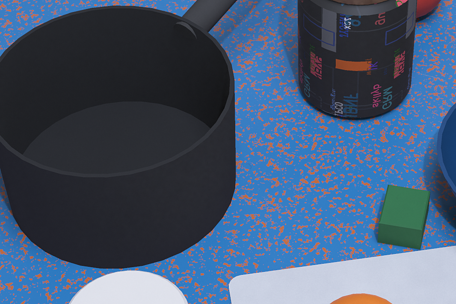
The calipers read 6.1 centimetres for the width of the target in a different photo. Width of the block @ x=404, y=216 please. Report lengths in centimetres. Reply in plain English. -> I'd say 3.1 cm.
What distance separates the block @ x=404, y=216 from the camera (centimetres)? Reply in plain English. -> It's roughly 95 cm from the lens.
